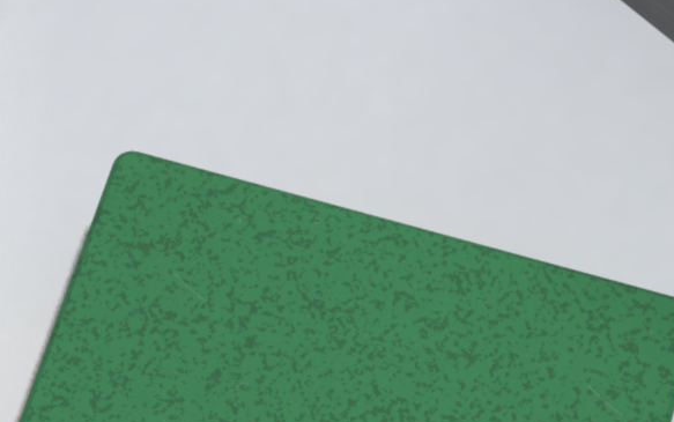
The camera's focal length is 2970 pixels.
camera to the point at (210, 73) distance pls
About 48.3 centimeters.
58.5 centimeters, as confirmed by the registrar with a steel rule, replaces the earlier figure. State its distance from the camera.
58.5 centimeters.
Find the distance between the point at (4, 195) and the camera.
About 57.3 centimeters.
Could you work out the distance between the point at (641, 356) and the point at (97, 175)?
About 12.1 centimeters.
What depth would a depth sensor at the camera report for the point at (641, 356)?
About 51.3 centimeters.
